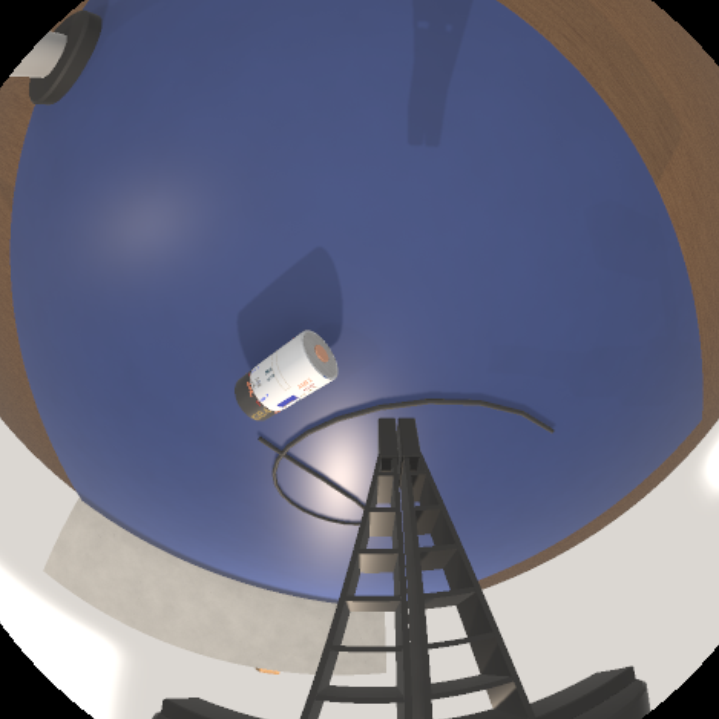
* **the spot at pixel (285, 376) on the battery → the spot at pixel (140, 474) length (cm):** 34
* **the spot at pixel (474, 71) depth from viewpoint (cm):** 8.5
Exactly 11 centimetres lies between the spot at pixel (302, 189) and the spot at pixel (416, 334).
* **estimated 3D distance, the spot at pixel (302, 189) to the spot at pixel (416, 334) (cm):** 11
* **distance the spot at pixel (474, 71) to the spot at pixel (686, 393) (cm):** 47.6
